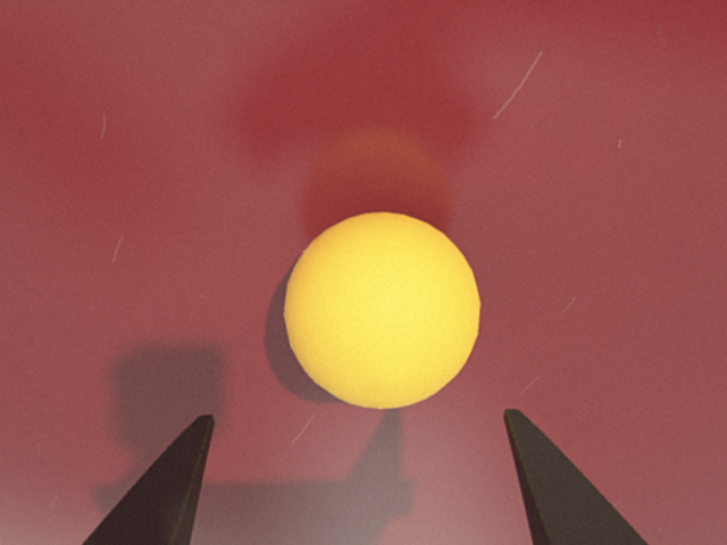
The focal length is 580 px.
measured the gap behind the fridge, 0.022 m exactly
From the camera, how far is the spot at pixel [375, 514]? approx. 0.277 m
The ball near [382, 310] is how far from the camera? approx. 0.136 m
